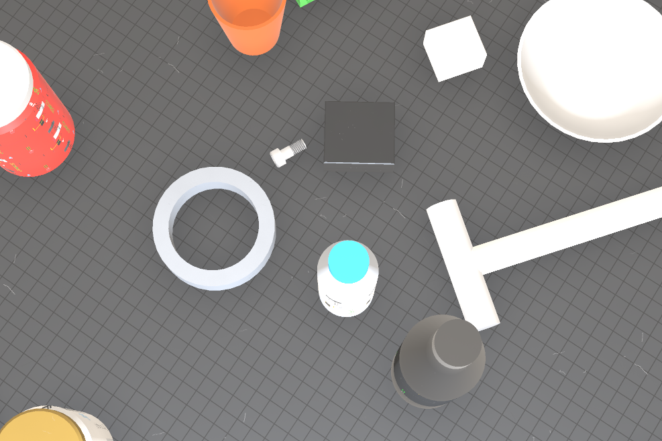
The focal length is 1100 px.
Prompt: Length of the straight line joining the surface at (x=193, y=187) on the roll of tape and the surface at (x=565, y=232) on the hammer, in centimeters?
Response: 31.5 cm

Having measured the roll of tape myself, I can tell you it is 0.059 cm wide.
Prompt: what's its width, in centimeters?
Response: That 0.059 cm doesn't fit this picture. I'd estimate 10.2 cm.

